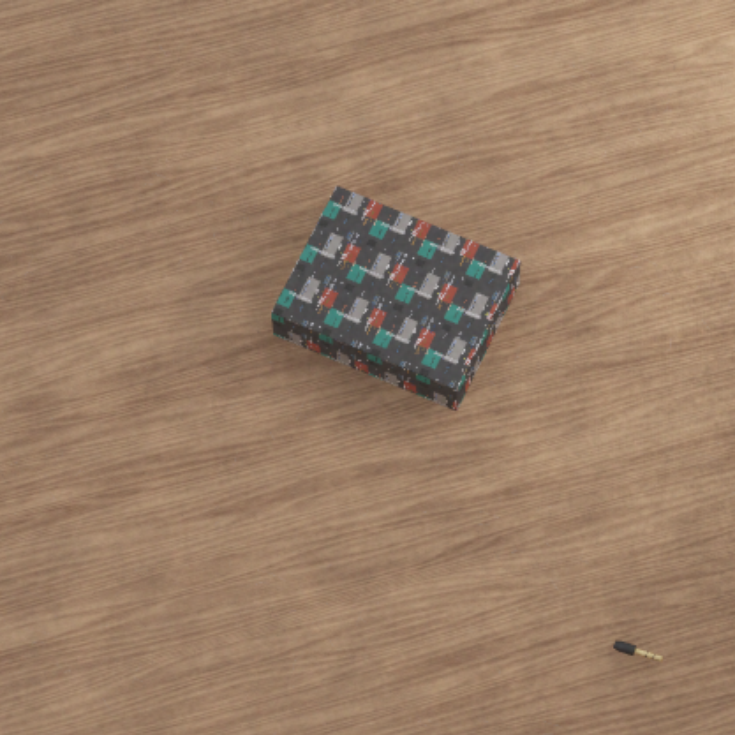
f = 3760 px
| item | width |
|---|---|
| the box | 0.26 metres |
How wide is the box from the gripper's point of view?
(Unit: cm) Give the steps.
Actual size = 26.0 cm (from the question)
There's nothing to calculate: the width is 26.0 cm.
